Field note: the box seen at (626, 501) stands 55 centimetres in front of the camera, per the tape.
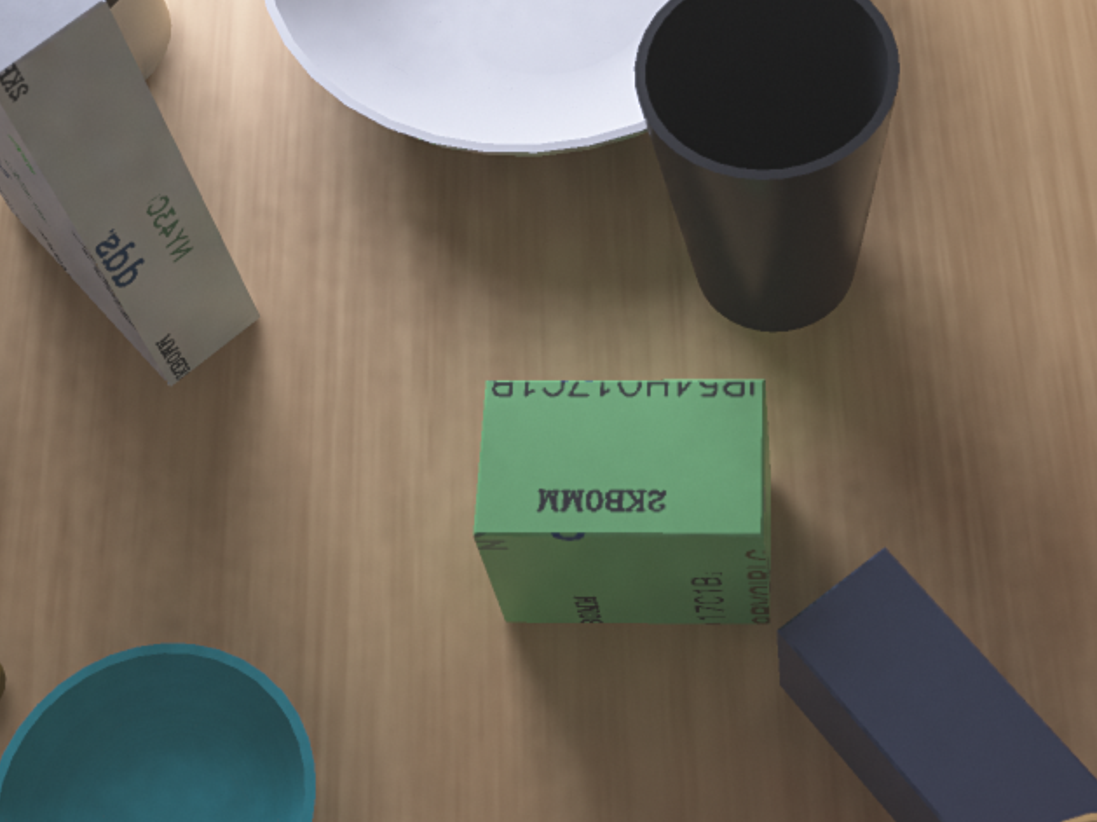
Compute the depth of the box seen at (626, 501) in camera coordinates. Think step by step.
Distance = 55.0 cm, as given
There's nothing to calculate: the depth is 55.0 cm.
